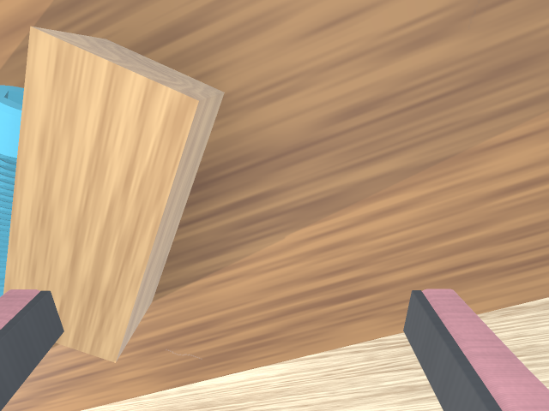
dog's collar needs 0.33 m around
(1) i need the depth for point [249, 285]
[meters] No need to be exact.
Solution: Approximately 0.14 m.
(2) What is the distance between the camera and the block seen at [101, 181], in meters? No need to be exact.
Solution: Roughly 0.09 m from the viewpoint.
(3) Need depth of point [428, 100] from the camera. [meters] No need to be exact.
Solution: The depth is 0.11 m.
